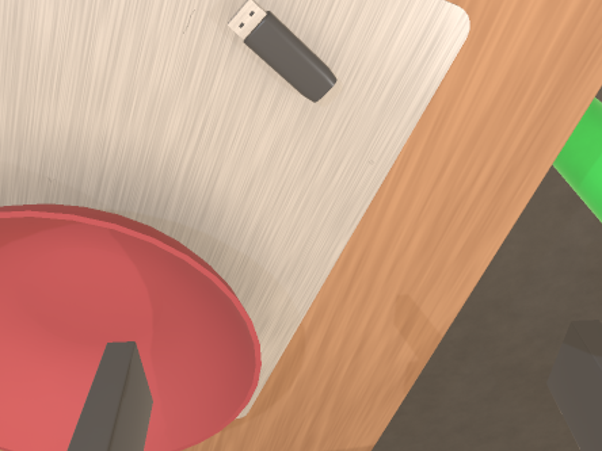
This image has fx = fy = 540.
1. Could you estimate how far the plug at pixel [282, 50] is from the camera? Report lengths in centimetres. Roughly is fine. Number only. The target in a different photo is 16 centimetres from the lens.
22
